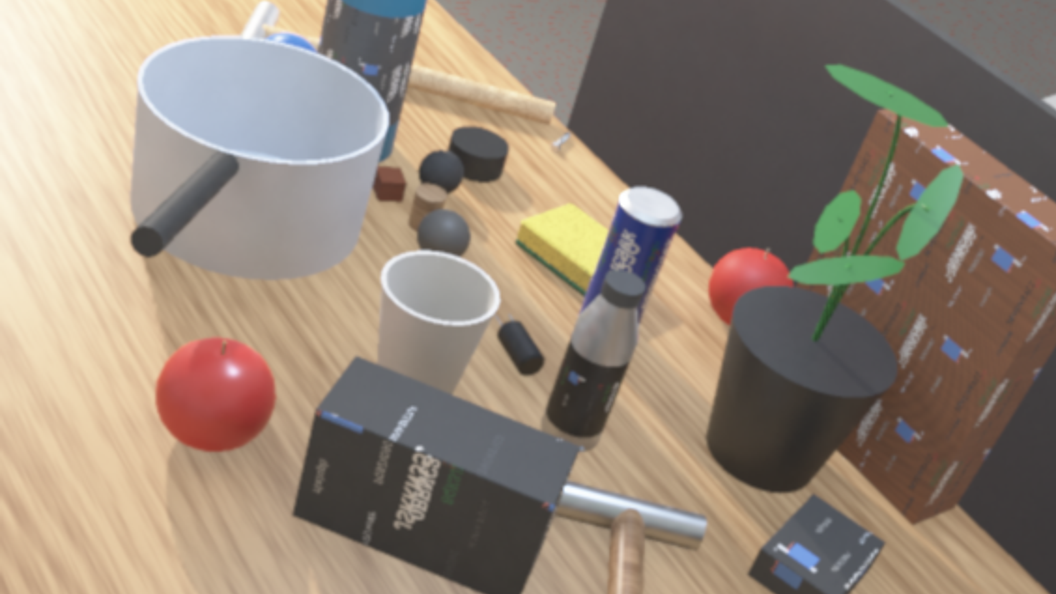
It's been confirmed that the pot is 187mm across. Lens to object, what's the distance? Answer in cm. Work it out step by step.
Physical span ≈ 18.7 cm, as given
Edges: (135, 132), (371, 185)
Apparent span = √((371 - 135)² + (185 - 132)²) = 242 px
Focal length ≈ 1330 px
Depth = focal length × physical span / apparent span = 1330 × 18.7 / 242 = 102.8 cm
